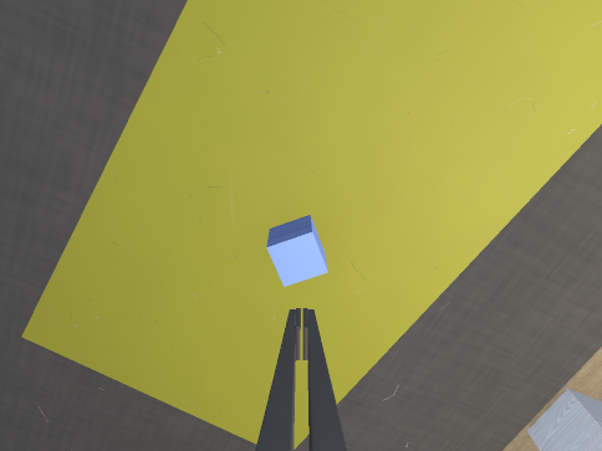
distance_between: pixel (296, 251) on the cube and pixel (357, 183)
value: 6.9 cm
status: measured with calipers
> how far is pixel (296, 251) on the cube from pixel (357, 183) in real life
6.9 cm
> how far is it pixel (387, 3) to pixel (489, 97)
9.4 cm
